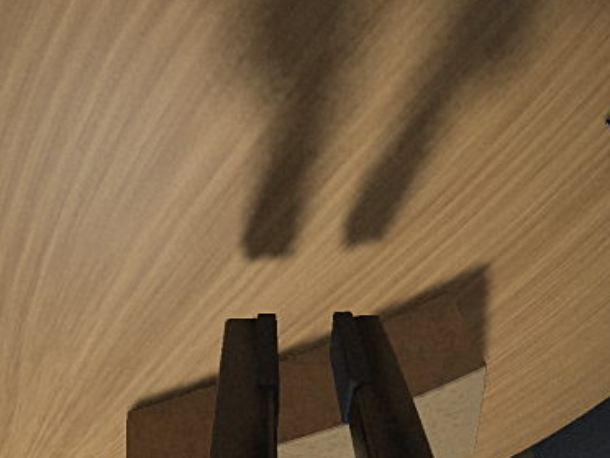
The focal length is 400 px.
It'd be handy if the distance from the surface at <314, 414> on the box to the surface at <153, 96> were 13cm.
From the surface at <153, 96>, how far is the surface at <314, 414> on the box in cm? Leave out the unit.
11.9
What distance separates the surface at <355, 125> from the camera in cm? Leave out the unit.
9.4
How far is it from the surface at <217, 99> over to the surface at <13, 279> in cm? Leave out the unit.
8.5
